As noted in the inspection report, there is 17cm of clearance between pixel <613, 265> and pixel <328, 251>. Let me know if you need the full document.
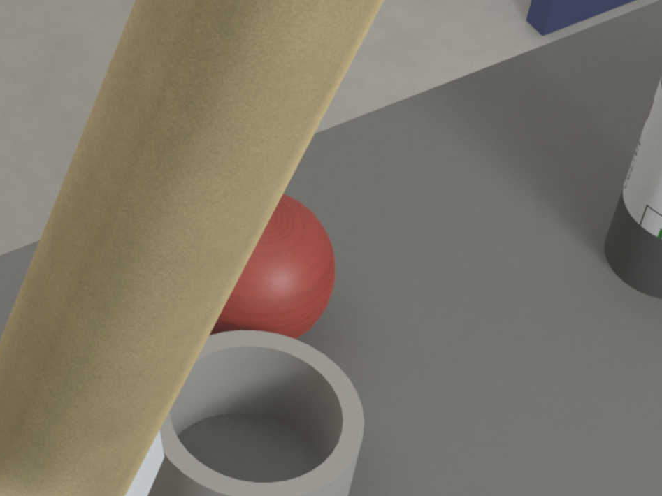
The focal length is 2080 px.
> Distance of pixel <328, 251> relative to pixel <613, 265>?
It comes to 17cm.
